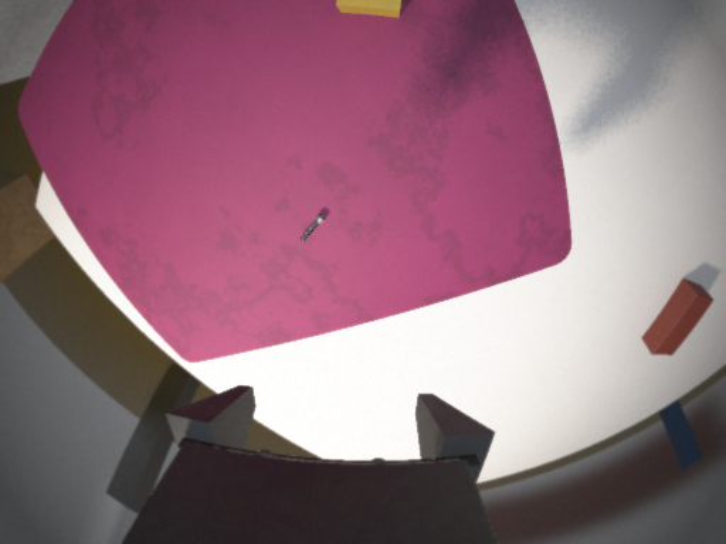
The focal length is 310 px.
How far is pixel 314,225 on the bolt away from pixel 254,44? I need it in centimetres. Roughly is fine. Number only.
13
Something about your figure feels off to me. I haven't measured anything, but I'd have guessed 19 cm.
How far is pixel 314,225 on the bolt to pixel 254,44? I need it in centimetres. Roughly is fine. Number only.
13
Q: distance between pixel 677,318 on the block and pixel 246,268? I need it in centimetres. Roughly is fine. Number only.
43
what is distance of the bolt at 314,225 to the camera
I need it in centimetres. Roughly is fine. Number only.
21
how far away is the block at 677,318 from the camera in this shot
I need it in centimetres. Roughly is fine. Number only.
20
